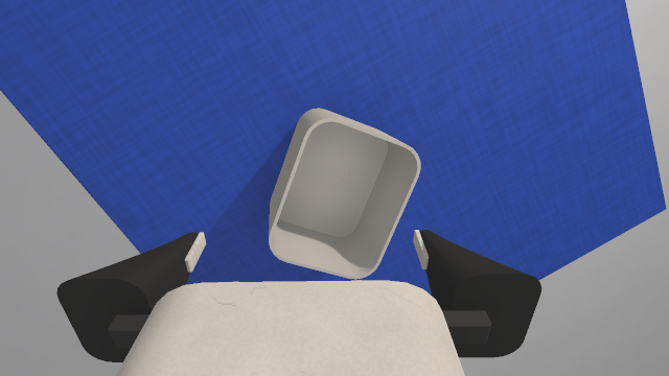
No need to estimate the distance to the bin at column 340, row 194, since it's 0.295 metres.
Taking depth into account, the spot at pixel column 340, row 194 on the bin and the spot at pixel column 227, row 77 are 0.123 metres apart.
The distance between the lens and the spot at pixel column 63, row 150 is 0.255 metres.
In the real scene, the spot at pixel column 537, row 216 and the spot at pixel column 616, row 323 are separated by 1.214 metres, point to point.
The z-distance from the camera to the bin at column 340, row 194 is 0.295 metres.
